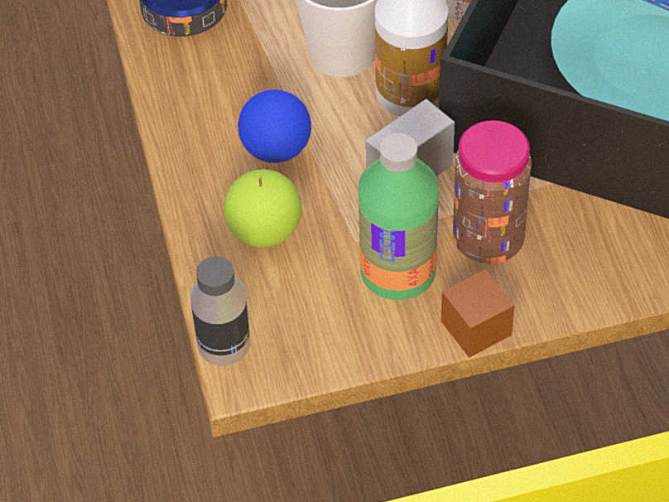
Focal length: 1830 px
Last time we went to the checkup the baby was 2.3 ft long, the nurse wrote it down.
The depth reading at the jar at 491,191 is 5 ft.
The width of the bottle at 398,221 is 0.2 ft.
